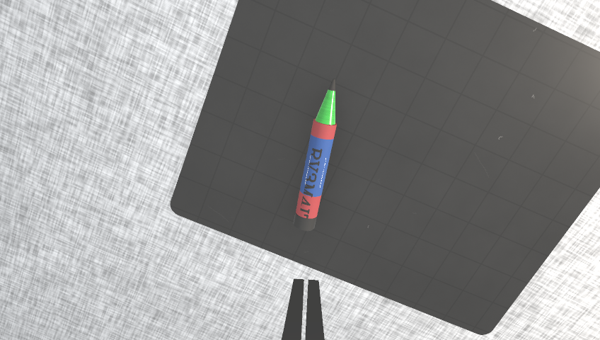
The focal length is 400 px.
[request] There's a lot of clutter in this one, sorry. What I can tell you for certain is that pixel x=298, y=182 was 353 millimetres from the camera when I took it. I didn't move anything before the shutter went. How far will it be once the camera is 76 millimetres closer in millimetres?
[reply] 277 millimetres
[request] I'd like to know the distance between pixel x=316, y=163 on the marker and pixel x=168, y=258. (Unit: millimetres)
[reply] 179 millimetres
